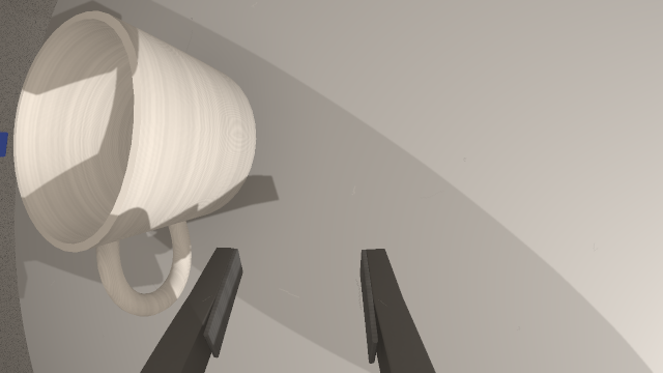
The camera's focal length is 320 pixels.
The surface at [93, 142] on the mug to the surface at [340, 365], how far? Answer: 183mm
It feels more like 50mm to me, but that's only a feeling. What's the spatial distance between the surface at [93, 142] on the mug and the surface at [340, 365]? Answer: 183mm
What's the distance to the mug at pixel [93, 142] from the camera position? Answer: 139mm
